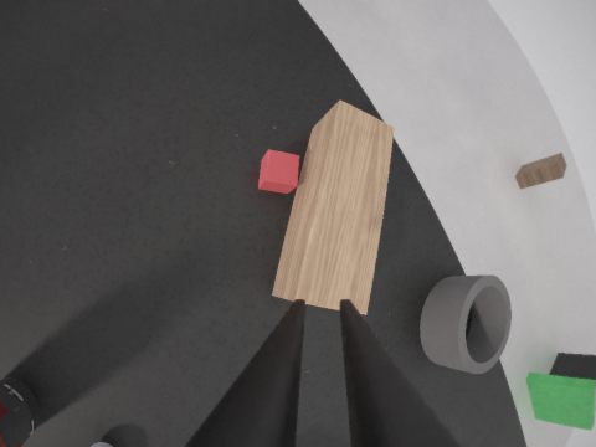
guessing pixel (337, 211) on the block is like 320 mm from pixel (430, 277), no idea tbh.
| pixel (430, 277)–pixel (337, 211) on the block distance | 148 mm |
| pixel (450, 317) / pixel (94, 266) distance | 280 mm |
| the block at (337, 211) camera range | 177 mm |
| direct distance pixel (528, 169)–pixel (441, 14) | 1494 mm |
